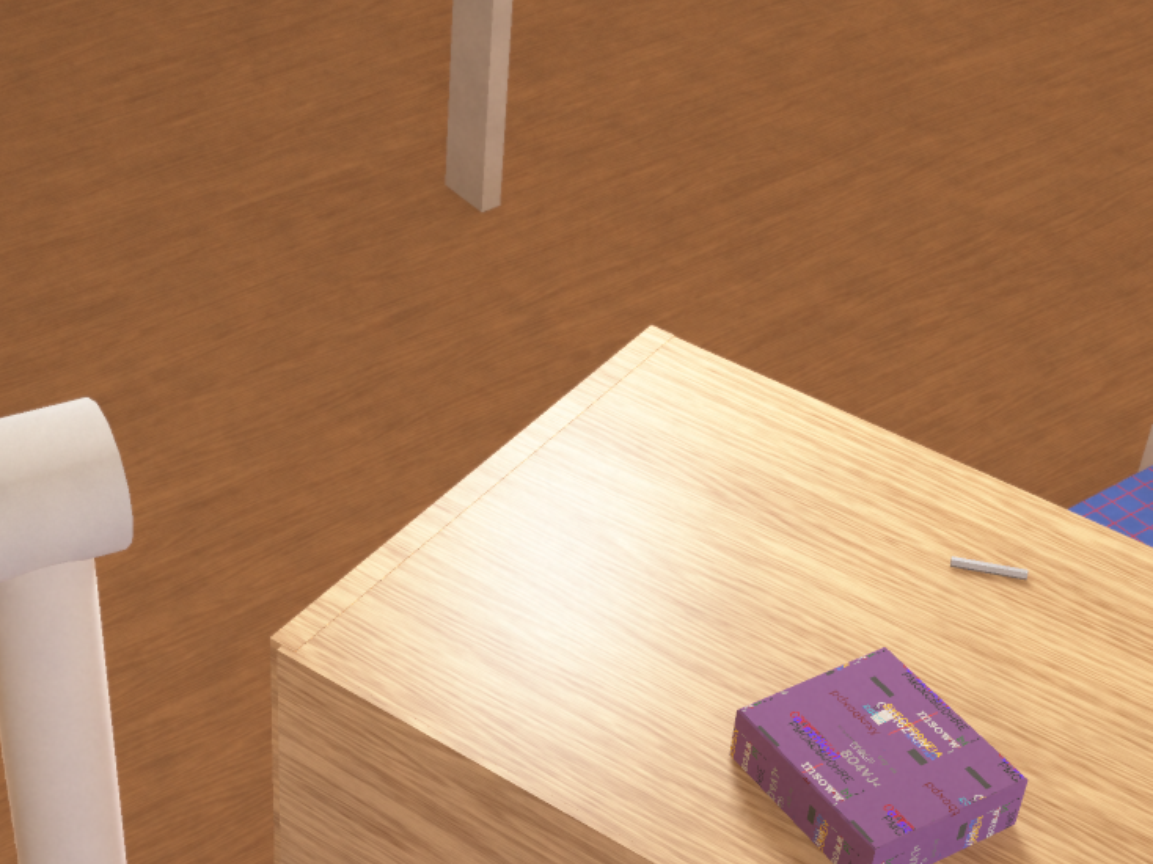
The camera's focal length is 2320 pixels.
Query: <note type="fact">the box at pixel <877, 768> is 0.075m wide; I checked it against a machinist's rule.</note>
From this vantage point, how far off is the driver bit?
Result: 0.846m.
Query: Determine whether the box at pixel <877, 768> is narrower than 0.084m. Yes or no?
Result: Yes.
